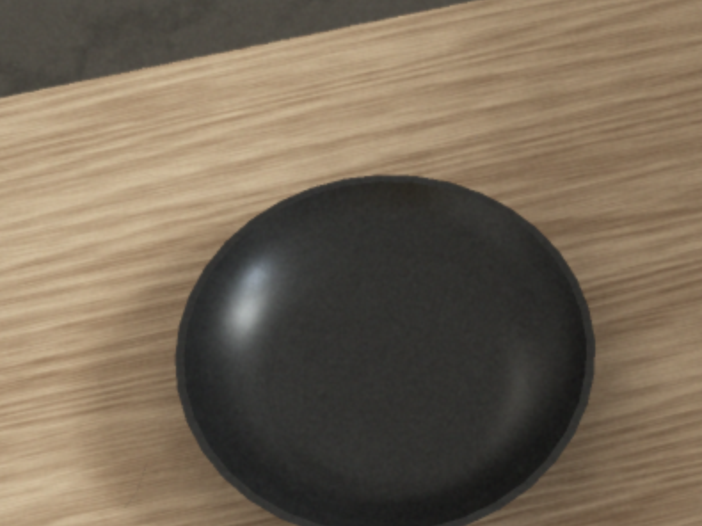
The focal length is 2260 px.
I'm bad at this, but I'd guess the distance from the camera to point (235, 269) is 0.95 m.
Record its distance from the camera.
around 0.797 m

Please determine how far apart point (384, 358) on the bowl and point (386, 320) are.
around 0.015 m

